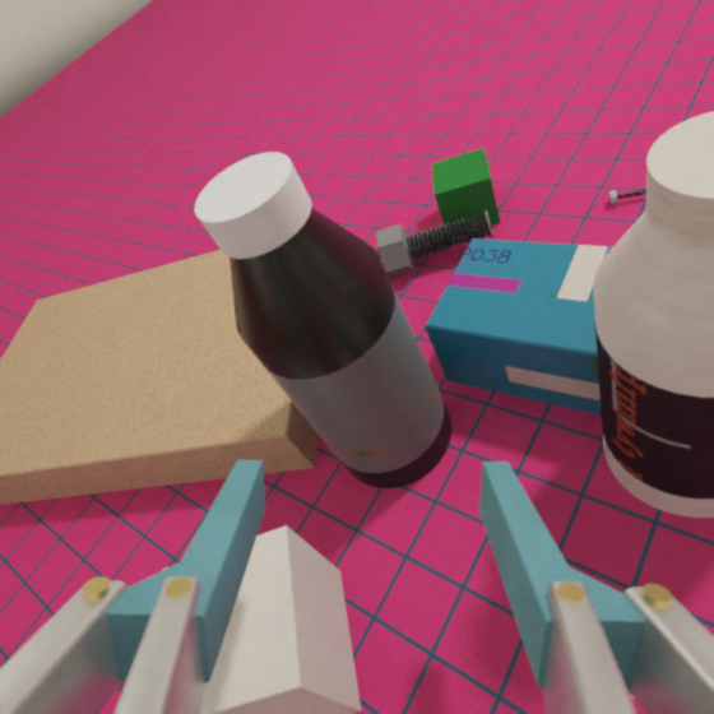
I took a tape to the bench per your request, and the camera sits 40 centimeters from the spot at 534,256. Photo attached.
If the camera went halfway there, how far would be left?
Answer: 20 centimeters
